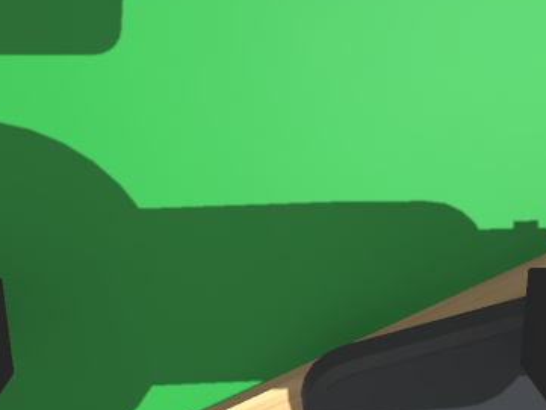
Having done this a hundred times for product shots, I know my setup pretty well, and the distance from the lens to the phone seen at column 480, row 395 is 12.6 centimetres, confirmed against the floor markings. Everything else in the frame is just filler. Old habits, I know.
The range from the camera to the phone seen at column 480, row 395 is 12.6 centimetres.
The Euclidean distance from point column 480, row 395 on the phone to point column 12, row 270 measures 10 centimetres.
